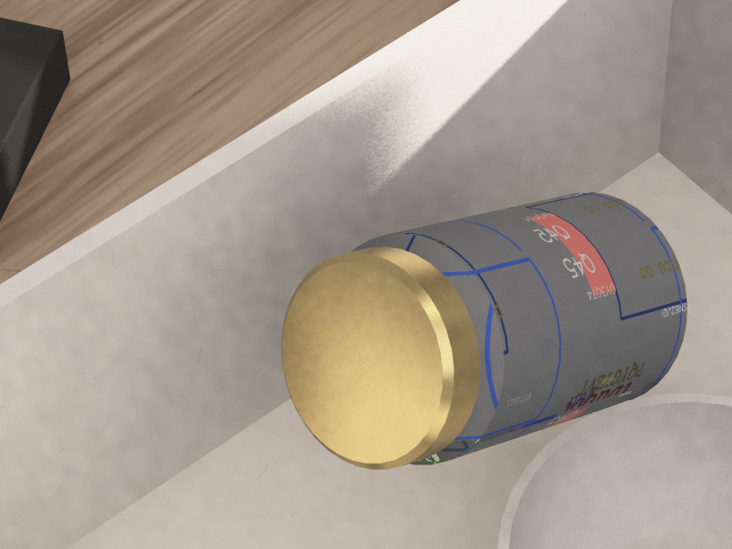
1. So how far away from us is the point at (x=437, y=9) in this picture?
about 0.918 metres
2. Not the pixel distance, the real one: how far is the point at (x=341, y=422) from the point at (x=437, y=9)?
about 0.247 metres
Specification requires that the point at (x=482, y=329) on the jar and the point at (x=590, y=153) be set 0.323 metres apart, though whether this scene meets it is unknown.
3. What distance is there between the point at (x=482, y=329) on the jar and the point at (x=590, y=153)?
about 0.161 metres
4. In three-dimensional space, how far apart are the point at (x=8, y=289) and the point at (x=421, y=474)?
about 0.158 metres
